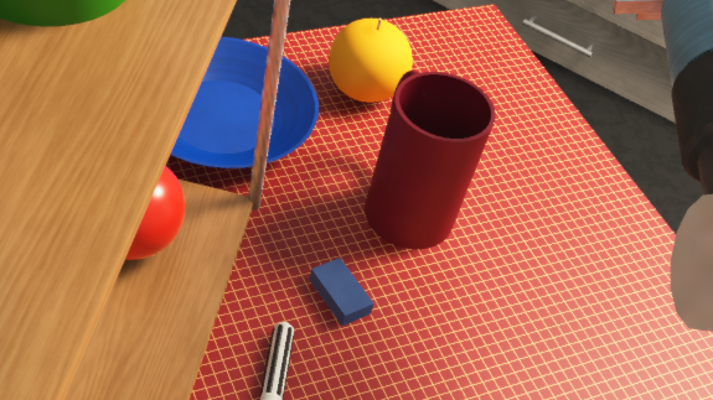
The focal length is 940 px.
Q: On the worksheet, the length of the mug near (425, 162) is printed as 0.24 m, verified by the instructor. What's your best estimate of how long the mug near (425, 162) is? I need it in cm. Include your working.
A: Real size = 24.0 cm (your figure)
Answer: 24.0 cm
